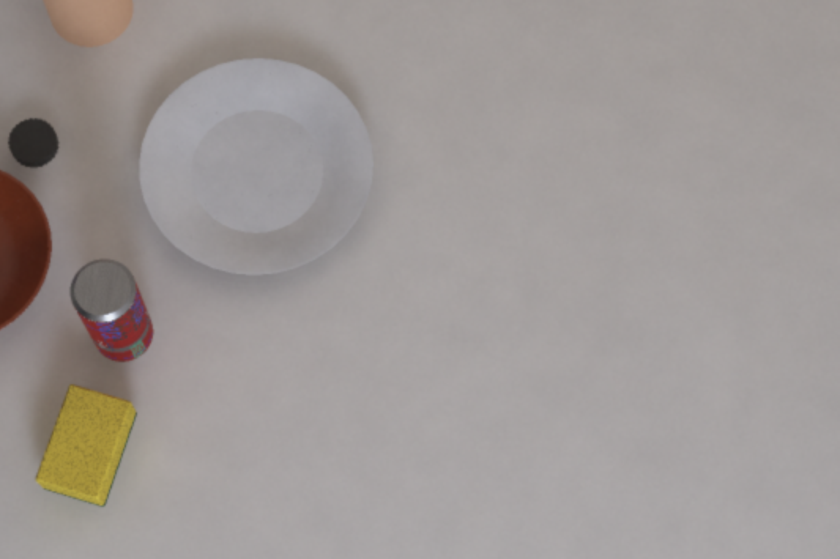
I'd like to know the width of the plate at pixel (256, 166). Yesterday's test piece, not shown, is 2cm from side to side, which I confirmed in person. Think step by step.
Depth: about 135.4 cm
Edges: (152, 218), (358, 115)
Size in the image = sqrt((358 - 152)^2 + (218 - 115)^2) = 230 px
Focal length: about 1490 px
Physical size = depth * size in the image / focal length = 135.4 * 230 / 1490 = 20.9 cm
